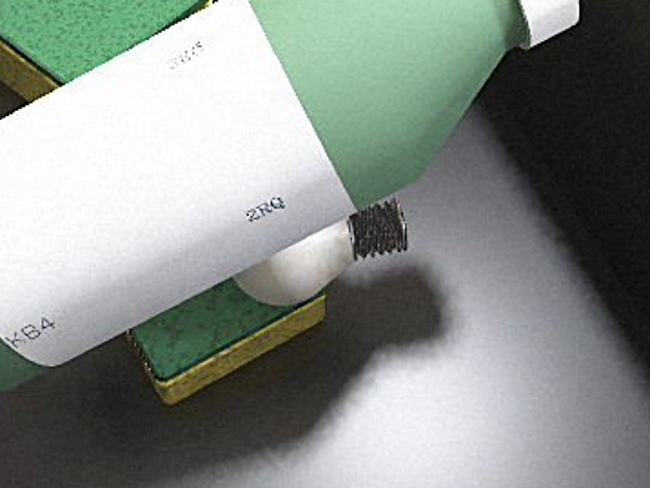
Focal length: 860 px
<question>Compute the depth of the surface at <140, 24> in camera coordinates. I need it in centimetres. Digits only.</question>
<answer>31.4</answer>
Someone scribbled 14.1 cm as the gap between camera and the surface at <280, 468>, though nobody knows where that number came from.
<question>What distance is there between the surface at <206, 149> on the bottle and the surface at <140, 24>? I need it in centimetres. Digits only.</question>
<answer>14.2</answer>
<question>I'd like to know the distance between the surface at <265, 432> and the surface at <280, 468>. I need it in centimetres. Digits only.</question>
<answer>1.3</answer>
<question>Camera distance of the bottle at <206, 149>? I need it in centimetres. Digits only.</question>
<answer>19.2</answer>
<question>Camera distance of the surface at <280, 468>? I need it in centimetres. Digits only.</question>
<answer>27.1</answer>
